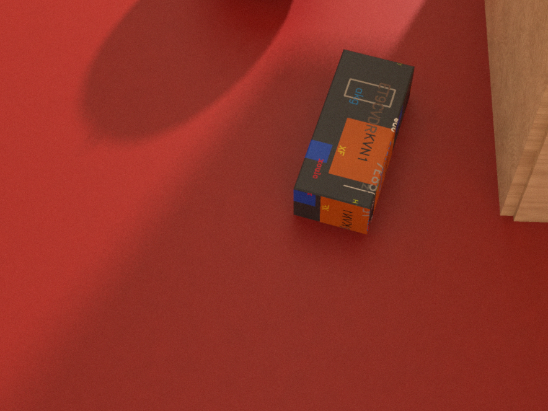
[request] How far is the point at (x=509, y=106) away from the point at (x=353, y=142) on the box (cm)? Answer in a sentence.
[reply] The point at (x=353, y=142) on the box and the point at (x=509, y=106) are 8.6 cm apart.
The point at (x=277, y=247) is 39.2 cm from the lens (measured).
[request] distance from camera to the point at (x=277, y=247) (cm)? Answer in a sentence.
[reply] The range from the camera to the point at (x=277, y=247) is 39.2 cm.
